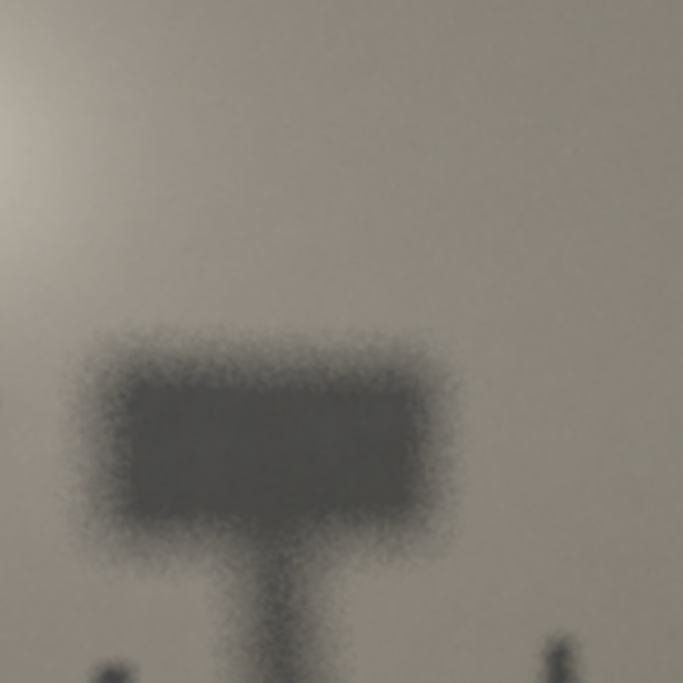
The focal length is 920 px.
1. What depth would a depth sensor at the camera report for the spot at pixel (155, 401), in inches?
7.6 inches
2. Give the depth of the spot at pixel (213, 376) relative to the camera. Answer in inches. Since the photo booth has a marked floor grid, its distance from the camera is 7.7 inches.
7.7 inches
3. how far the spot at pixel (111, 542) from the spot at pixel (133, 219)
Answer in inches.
2.7 inches
